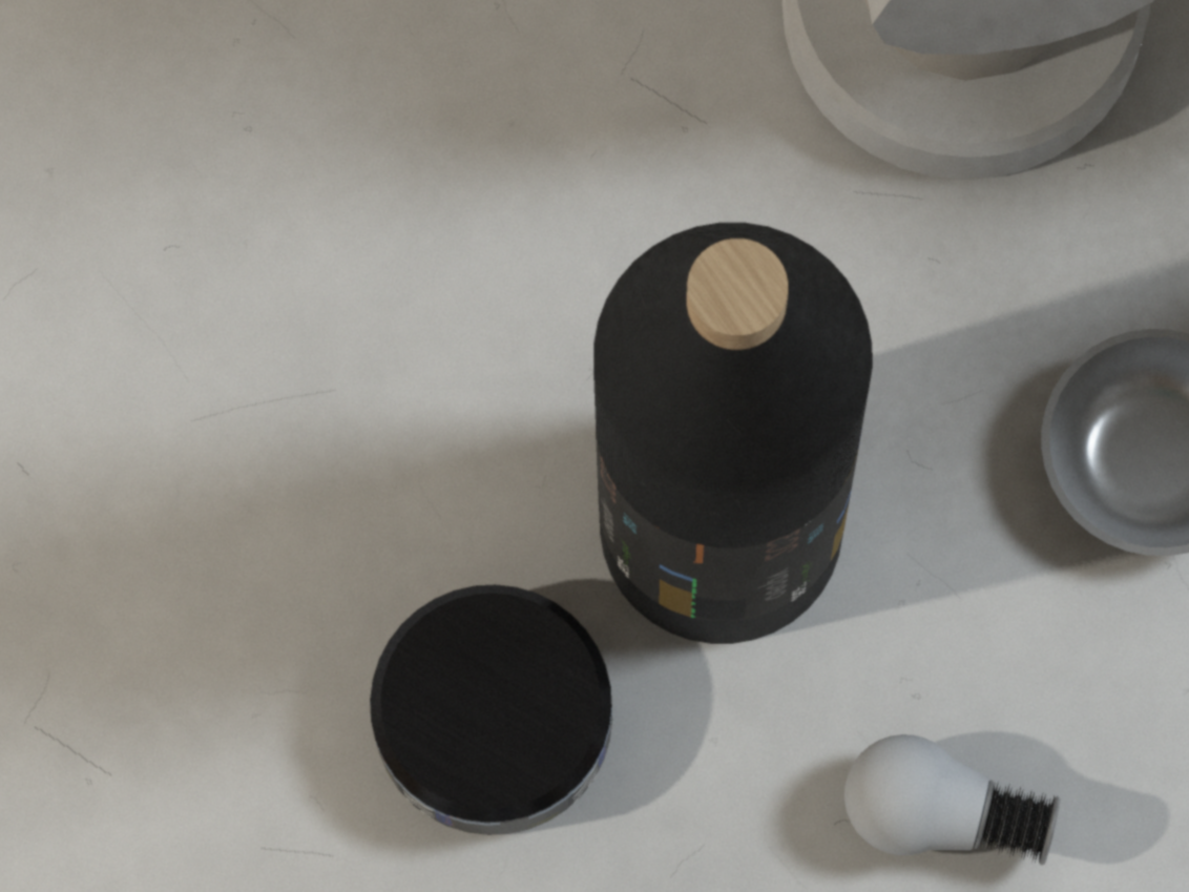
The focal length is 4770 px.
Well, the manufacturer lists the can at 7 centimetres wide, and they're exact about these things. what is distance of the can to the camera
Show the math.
Actual span = 7.0 cm (from the question)
Endpoints: (370, 718), (611, 701)
Span in the image = √((611 − 370)² + (718 − 701)²) = 242 px
Distance = focal length × actual span / span in the image = 4770 × 7.0 / 242 = 138.0 cm
